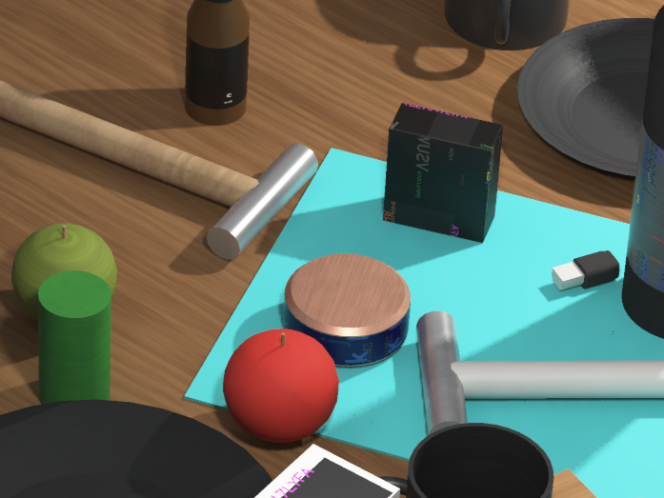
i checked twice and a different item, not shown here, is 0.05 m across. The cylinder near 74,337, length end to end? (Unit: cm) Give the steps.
Distance ≈ 268.8 cm
Endpoints: (74, 270), (74, 399)
Span in the image = 399 − 270 = 129 px
Focal length ≈ 4080 px
Physical span = distance × span in the image ÷ focal length = 268.8 × 129 ÷ 4080 = 8.5 cm
